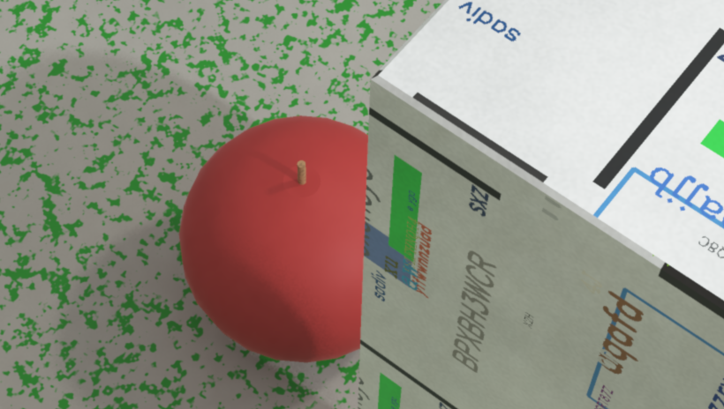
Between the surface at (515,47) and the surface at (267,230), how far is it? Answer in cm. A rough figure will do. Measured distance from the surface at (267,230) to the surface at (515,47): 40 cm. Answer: 40
